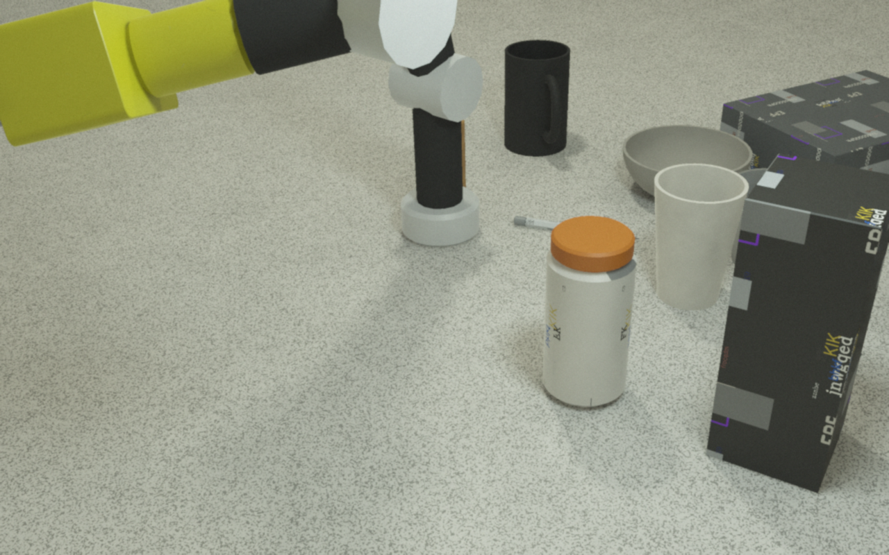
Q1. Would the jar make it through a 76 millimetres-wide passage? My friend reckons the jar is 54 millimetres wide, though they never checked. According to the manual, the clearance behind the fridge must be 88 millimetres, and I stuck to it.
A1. Yes.

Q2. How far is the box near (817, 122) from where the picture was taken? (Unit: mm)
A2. 984

